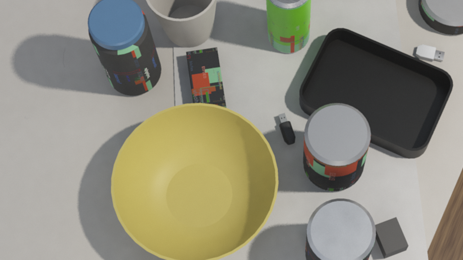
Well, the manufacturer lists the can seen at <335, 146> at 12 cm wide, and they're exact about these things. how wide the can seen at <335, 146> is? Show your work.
Actual size ≈ 12.0 cm, as given
So the width is 12.0 cm.
